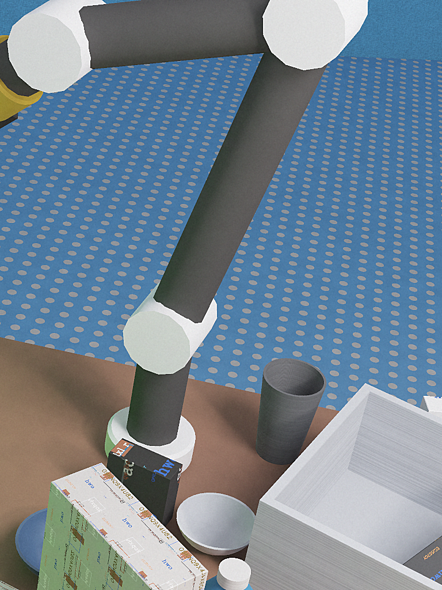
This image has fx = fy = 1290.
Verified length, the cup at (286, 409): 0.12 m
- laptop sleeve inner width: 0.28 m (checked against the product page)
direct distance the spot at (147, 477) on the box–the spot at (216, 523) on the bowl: 0.1 m
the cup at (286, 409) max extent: 0.12 m
